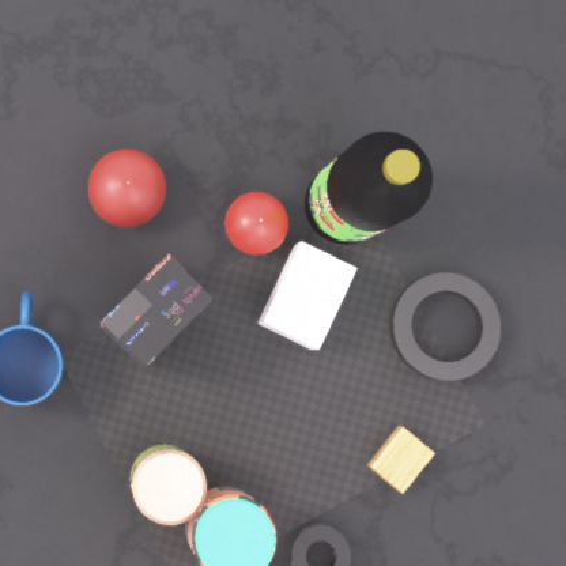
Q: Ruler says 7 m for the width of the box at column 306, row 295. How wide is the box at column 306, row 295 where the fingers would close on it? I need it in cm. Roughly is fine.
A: Roughly 7 centimetres. The 7 m figure must have the wrong number or unit.
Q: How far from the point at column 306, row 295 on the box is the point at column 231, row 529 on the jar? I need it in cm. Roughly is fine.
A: Approximately 26 centimetres
